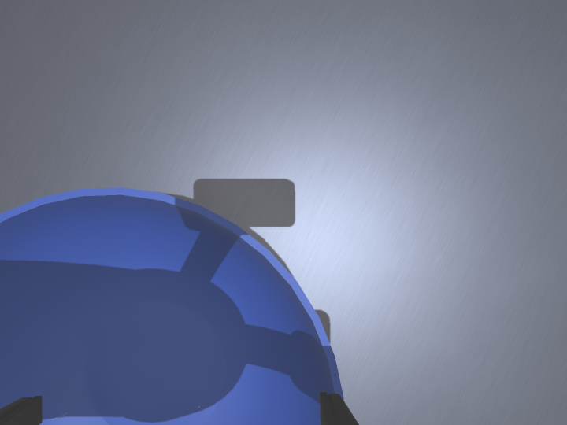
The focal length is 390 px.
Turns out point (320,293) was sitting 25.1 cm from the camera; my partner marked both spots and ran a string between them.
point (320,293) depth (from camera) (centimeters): 25.1
